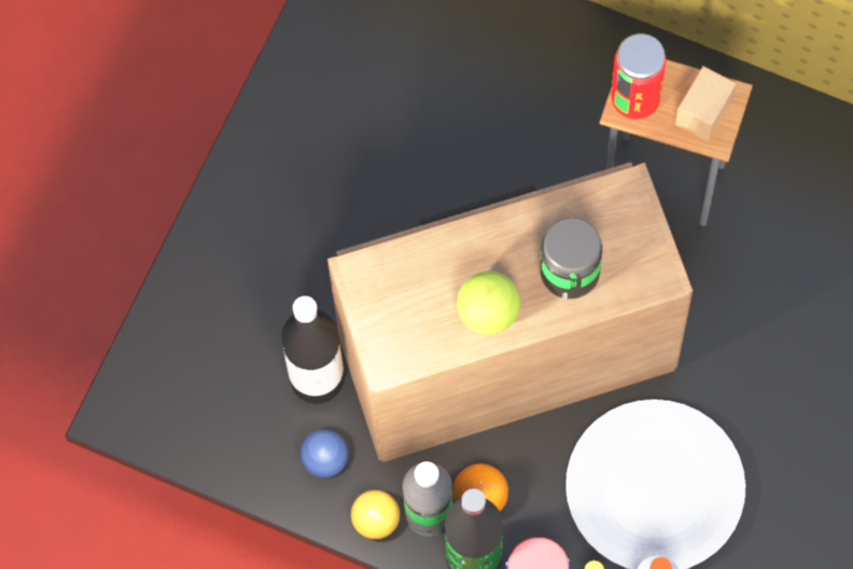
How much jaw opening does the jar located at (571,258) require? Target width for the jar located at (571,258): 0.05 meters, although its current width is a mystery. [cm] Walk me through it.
Depth ≈ 365.0 cm
Edge pixels: (541, 255), (601, 261)
Size in pixels = sqrt((601 - 541)^2 + (261 - 255)^2) = 60 px
Focal length ≈ 2870 px
Physical size = depth * size in pixels / focal length = 365.0 * 60 / 2870 = 7.6 cm
